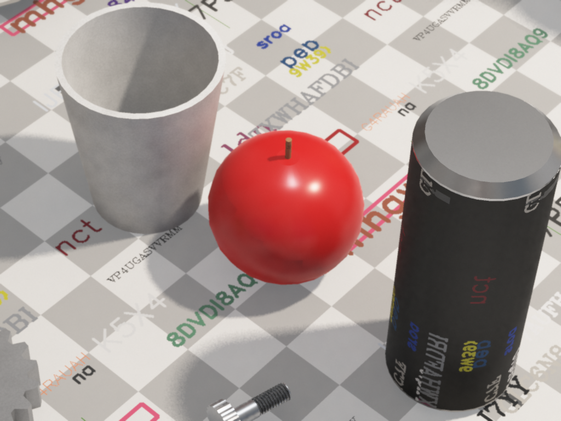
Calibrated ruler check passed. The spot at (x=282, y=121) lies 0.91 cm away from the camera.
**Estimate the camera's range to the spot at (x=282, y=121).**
I think there's been a mix-up: it looks like 74.7 cm, not 0.91 cm.

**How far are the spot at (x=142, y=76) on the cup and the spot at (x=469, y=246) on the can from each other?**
about 20.1 cm

